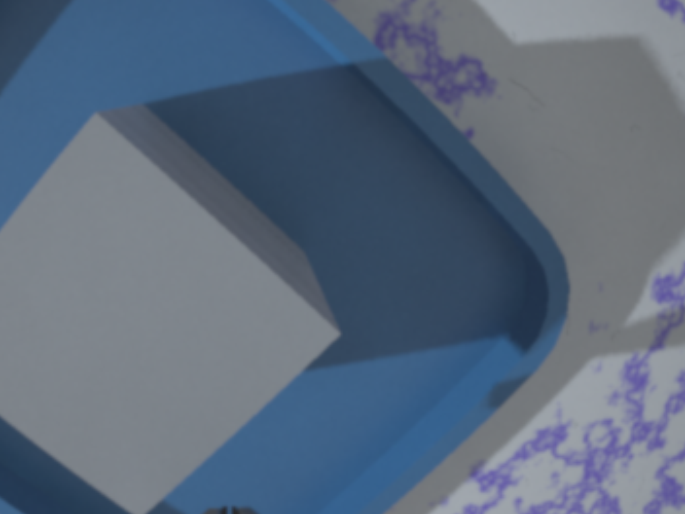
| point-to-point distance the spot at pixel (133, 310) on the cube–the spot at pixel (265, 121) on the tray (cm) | 6.6 |
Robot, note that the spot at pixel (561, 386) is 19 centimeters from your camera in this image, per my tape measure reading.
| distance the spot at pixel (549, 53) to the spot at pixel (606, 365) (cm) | 9.9 |
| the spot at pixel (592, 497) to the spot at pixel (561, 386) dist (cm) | 5.4 |
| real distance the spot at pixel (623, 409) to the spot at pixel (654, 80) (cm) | 10.8 |
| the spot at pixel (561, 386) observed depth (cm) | 19 |
